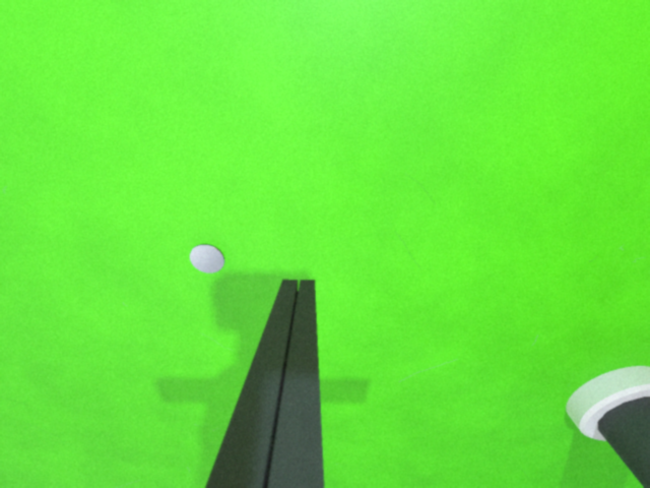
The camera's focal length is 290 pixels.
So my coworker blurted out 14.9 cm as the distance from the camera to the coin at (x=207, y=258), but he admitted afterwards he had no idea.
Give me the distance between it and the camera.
18.9 cm

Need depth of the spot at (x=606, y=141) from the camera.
16.3 cm

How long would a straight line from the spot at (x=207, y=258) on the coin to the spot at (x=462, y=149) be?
16.8 cm

